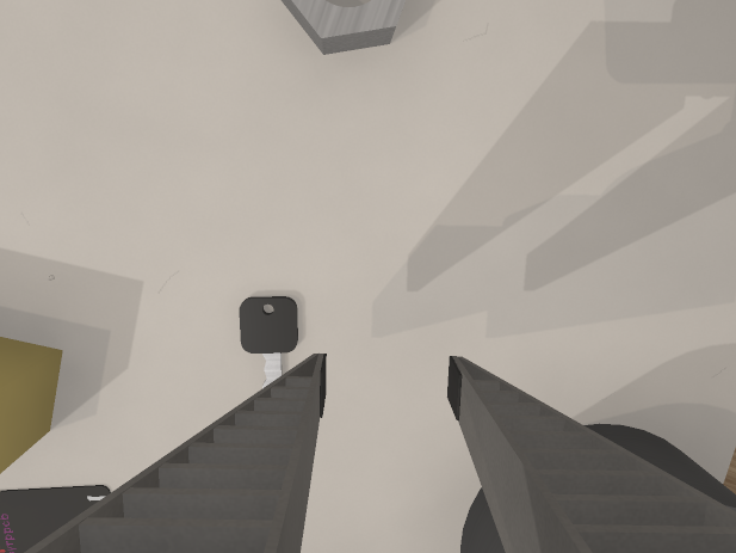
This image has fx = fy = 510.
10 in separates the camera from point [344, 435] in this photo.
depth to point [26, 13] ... 8 in.
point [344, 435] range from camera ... 10 in.
